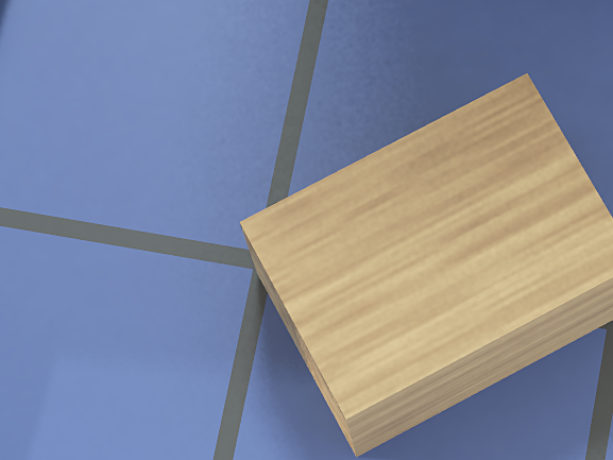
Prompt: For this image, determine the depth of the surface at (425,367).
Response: Roughly 28.1cm

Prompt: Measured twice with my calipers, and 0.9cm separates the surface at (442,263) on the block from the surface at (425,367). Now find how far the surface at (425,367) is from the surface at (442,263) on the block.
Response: 0.9cm

